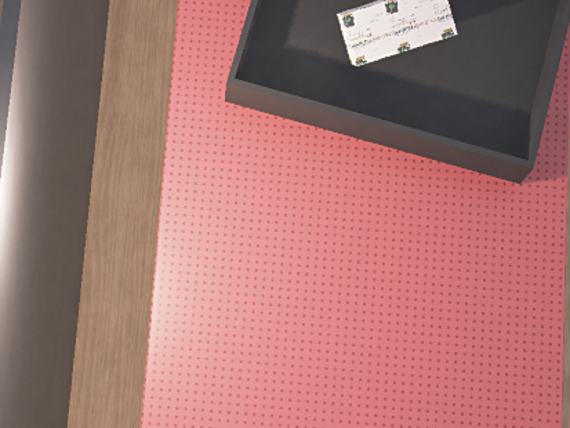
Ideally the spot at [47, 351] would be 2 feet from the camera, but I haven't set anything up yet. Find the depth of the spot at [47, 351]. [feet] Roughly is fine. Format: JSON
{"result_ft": 7}
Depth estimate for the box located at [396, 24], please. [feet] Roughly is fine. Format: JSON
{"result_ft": 6}
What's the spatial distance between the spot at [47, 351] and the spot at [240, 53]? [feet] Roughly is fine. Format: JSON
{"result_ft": 2}
